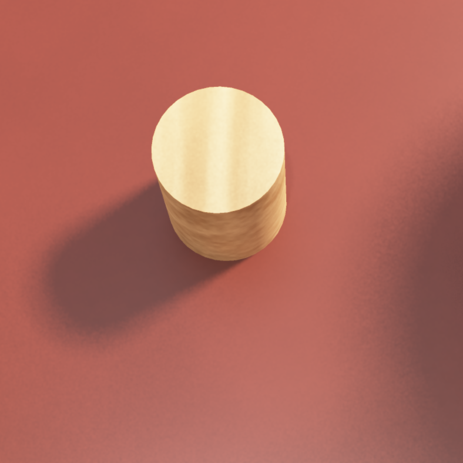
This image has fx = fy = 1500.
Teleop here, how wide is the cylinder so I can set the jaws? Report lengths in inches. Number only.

1

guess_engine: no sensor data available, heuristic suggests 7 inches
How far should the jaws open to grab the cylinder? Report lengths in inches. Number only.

1

